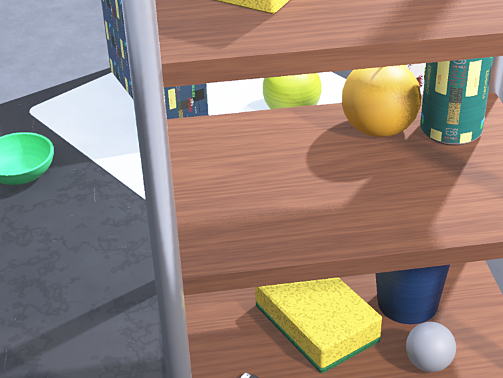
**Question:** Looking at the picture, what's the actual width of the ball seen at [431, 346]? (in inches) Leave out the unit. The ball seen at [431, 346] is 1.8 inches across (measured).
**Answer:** 1.8

